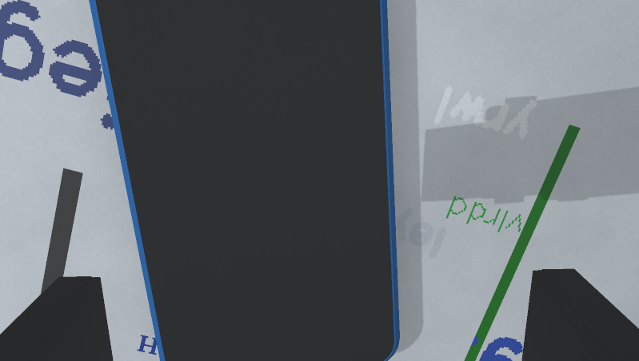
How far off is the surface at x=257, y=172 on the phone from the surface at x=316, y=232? 0.023 metres
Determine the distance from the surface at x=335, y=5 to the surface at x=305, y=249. 0.065 metres
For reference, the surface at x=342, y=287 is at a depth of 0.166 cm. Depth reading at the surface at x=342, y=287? About 0.166 metres, going by the photo. Is 0.166 cm a typo?
